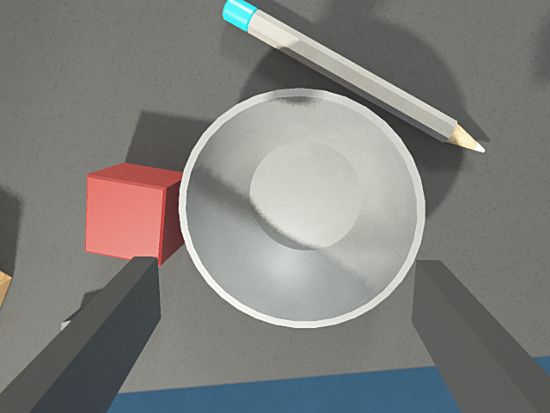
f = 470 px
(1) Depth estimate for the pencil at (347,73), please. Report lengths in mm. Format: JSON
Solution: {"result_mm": 202}
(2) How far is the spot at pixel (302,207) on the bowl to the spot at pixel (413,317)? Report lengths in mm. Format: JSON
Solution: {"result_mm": 99}
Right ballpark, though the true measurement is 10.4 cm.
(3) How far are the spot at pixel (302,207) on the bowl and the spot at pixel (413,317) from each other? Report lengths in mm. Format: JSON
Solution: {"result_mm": 104}
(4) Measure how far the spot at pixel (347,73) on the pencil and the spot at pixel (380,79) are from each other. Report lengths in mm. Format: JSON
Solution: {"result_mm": 16}
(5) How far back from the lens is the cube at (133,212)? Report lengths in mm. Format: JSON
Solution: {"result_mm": 215}
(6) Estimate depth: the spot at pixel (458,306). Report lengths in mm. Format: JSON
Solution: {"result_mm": 109}
